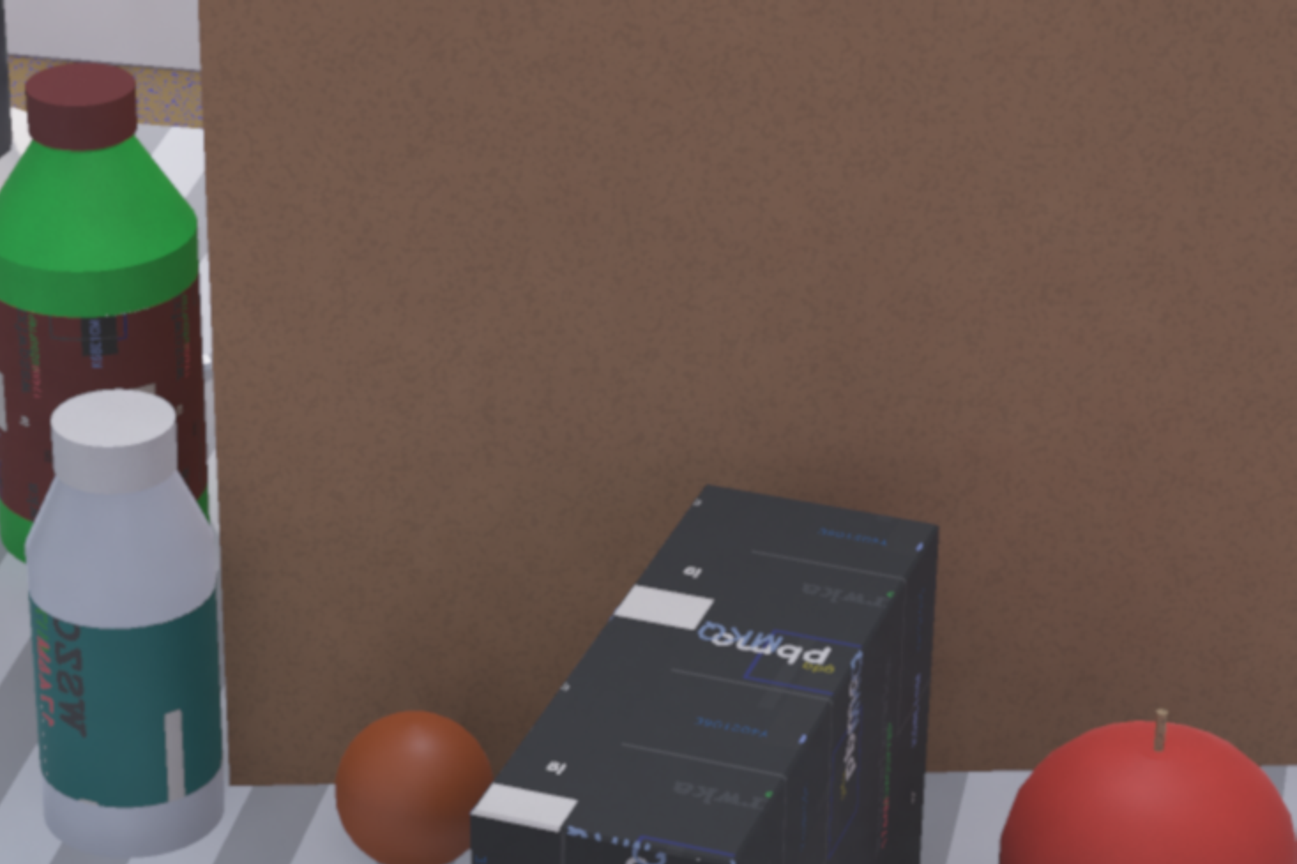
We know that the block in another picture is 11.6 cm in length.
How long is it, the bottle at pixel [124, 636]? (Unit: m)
0.119
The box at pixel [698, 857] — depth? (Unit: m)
0.884
